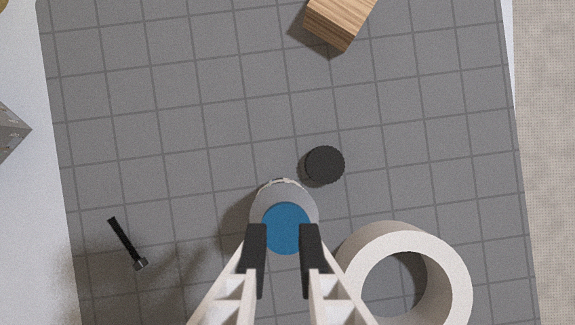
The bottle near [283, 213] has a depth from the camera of 208mm.
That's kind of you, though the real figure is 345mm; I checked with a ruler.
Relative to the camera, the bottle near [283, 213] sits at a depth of 345mm.
